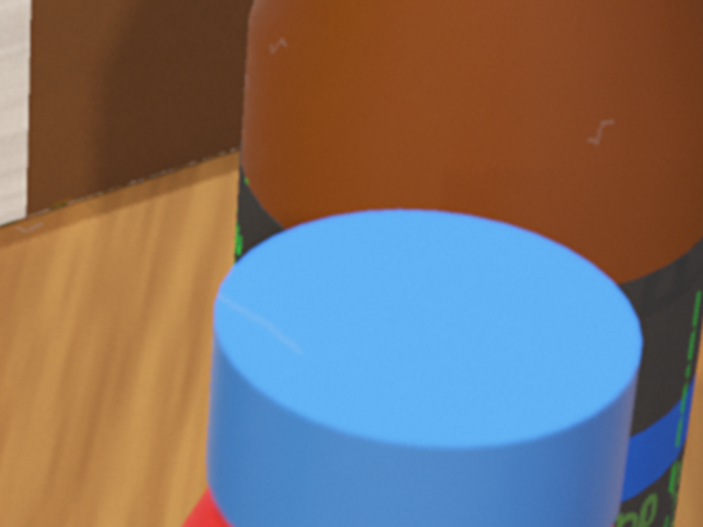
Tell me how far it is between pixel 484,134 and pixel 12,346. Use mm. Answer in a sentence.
A string stretched from pixel 484,134 to pixel 12,346 would measure 156 millimeters.
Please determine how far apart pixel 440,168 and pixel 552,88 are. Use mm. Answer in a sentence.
Pixel 440,168 and pixel 552,88 are 12 millimeters apart.
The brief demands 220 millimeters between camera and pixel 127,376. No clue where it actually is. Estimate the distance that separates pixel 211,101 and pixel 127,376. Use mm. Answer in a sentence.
From pixel 211,101 to pixel 127,376 it is 55 millimeters.
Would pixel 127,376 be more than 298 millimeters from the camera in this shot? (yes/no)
Yes.
